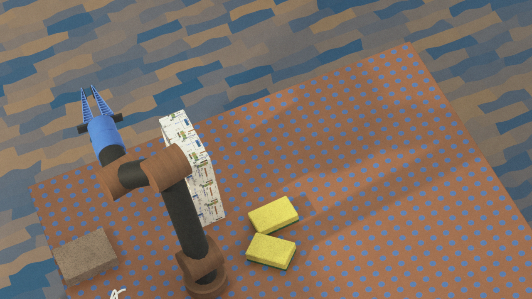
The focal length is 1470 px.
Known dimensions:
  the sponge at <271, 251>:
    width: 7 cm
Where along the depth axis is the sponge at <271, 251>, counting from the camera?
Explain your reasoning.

True span = 7.0 cm (given)
Edges: (267, 266), (274, 237)
Span in pixels = √((274 - 267)² + (266 - 237)²) = 30 px
Distance = focal length × true span / span in pixels = 1470 × 7.0 / 30 = 343.0 cm
